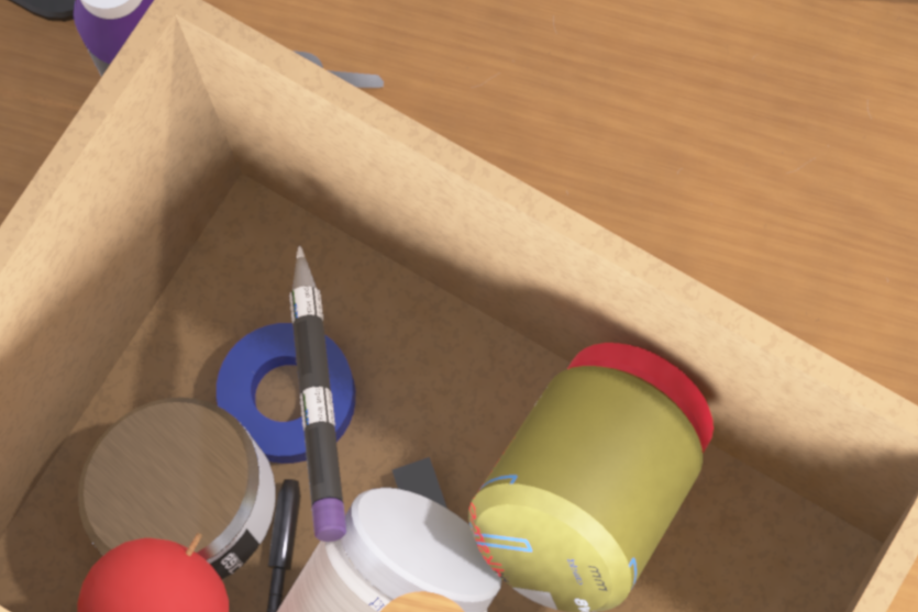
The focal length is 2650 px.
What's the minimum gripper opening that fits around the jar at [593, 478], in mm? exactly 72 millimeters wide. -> 72
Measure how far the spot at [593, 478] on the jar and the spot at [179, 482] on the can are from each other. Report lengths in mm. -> 212
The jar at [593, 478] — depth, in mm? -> 1063
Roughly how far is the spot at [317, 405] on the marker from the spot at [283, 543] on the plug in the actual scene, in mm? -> 124
